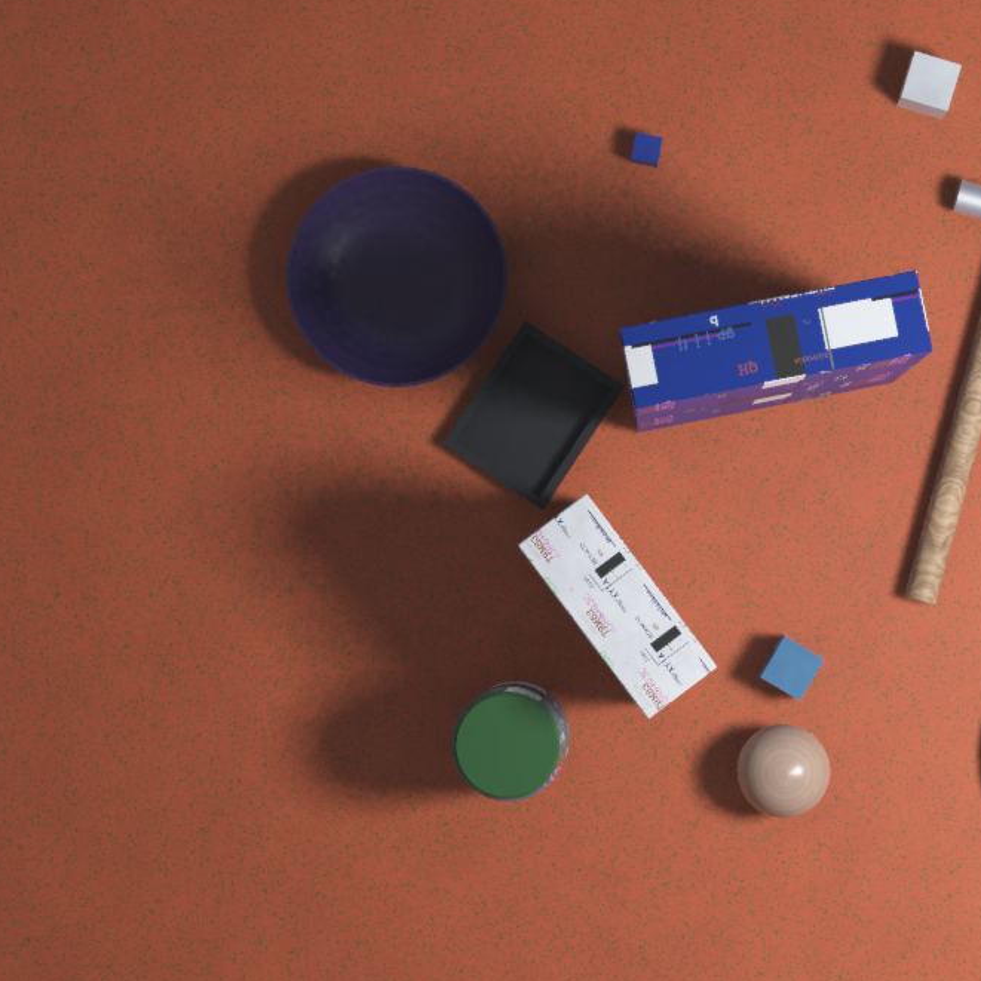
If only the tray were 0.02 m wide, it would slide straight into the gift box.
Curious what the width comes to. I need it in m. 0.09
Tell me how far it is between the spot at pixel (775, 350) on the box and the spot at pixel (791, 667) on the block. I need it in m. 0.34
